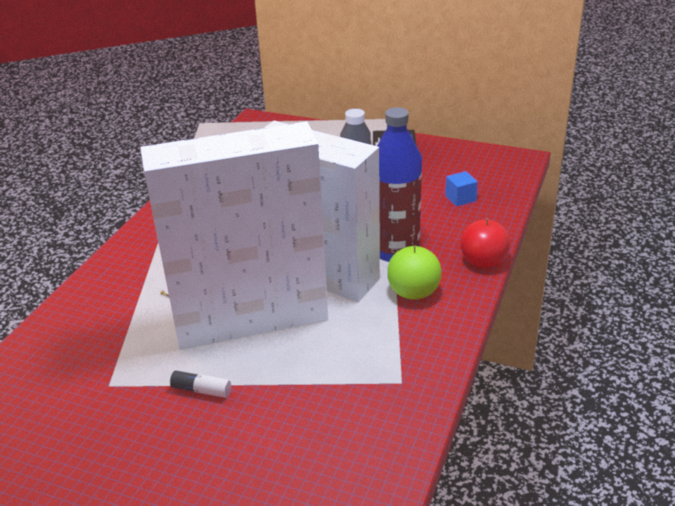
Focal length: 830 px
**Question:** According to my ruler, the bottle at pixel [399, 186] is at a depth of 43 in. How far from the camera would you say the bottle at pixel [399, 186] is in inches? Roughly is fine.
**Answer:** 43

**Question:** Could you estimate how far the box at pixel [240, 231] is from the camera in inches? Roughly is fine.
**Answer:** 38

